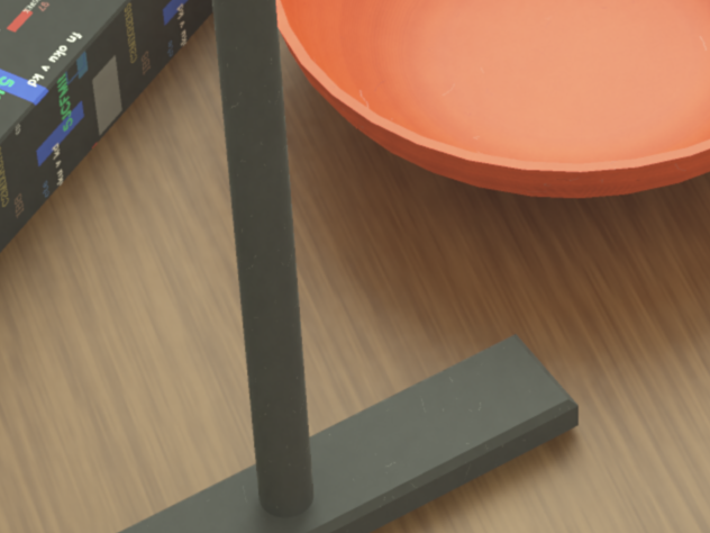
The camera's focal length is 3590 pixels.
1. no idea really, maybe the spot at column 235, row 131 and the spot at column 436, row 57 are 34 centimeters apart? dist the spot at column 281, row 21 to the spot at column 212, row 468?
approximately 13.1 centimeters
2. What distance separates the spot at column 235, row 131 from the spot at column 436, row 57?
approximately 23.1 centimeters
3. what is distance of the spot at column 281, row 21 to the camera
approximately 99.3 centimeters
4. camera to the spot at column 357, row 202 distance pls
approximately 100.6 centimeters
